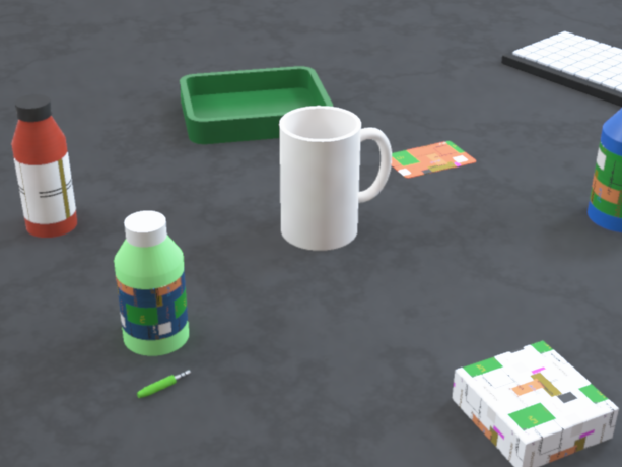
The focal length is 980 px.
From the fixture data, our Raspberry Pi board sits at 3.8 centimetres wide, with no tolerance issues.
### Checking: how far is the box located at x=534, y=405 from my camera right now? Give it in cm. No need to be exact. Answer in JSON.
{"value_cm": 67}

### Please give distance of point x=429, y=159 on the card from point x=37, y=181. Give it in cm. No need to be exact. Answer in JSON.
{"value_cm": 41}

